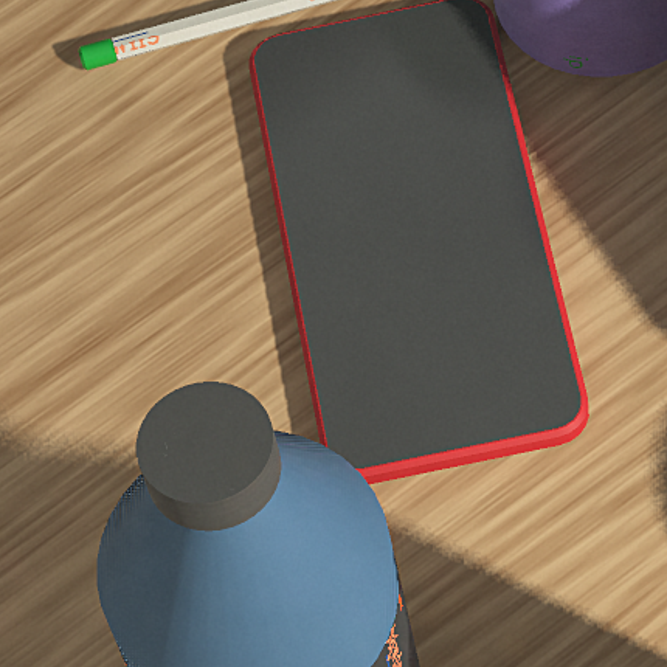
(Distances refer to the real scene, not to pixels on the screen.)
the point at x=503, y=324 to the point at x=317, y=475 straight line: 19.3 cm.
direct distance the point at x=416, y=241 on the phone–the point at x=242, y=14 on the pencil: 10.4 cm.
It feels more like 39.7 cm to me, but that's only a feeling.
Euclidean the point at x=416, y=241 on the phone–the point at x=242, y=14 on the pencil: 10.4 cm.
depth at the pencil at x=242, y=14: 92 cm.
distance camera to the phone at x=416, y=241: 86.8 cm.
